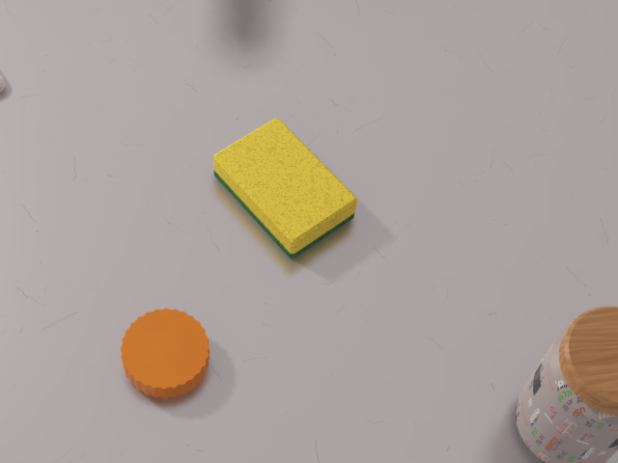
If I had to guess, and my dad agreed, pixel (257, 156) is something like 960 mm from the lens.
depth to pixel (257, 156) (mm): 719
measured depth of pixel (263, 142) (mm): 727
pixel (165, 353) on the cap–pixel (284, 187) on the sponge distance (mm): 148
